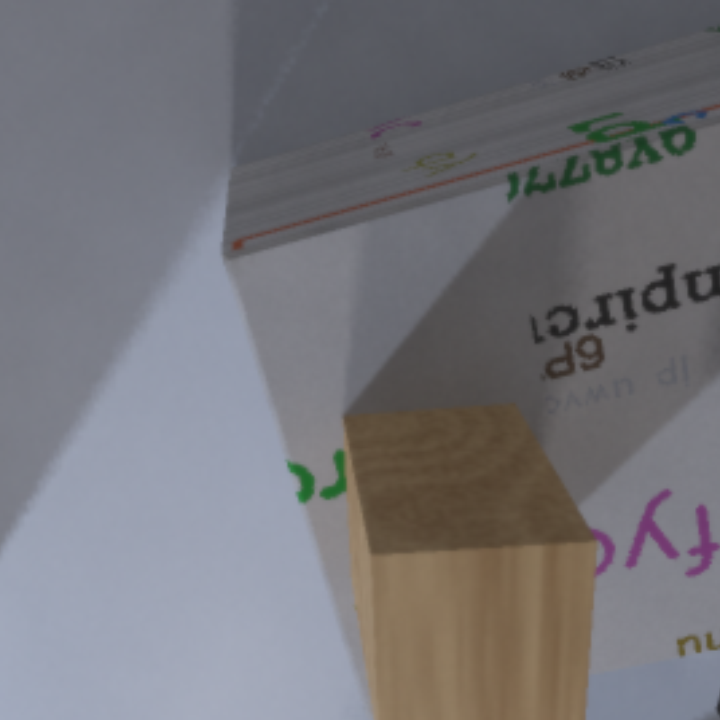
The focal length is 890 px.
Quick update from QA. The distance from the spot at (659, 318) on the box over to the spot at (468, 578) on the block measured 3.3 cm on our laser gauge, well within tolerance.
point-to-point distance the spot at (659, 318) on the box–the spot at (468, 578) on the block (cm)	3.3
